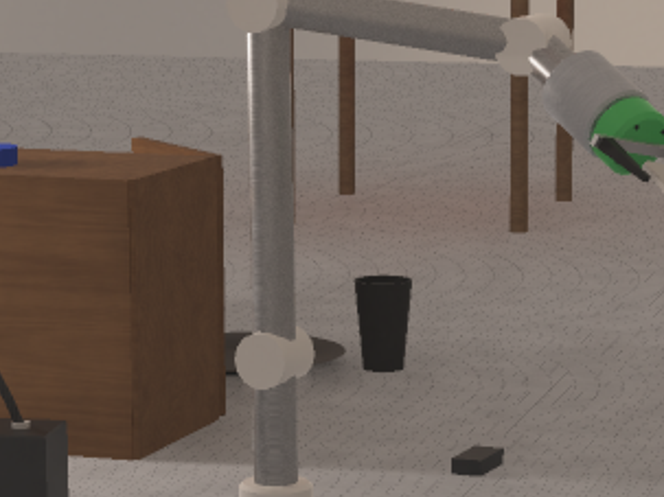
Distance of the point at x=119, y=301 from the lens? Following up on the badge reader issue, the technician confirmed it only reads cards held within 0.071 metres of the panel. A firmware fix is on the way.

3.06 metres

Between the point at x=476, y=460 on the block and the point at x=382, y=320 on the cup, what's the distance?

0.56 metres

